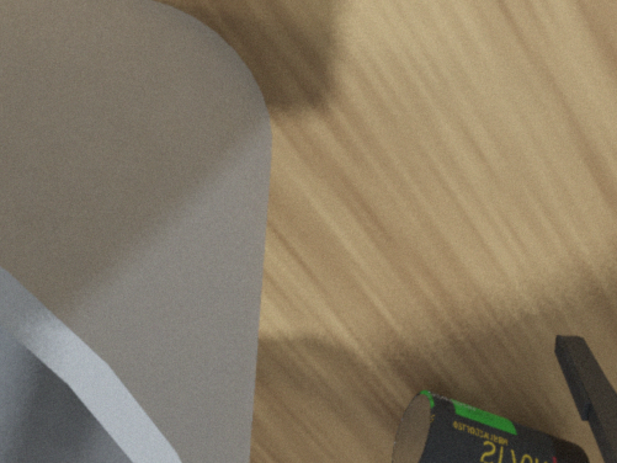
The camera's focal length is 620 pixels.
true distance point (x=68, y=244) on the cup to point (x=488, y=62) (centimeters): 12
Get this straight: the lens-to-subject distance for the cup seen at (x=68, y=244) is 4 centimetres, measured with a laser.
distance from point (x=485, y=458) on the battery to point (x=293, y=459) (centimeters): 6
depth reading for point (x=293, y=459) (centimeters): 18
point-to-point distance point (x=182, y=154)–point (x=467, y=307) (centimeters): 10
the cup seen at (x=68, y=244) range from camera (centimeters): 4
